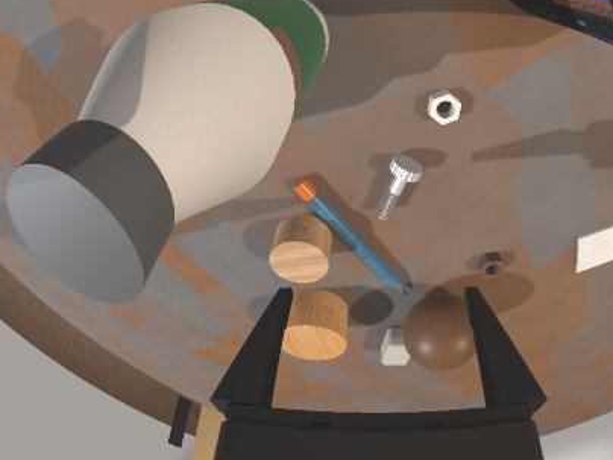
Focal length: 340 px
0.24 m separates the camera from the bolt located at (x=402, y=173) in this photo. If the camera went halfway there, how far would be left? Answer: 0.12 m
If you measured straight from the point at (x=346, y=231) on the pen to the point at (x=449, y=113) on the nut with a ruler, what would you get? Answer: 0.135 m
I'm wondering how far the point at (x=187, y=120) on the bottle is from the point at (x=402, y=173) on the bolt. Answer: 0.192 m
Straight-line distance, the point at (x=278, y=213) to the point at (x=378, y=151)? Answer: 0.109 m
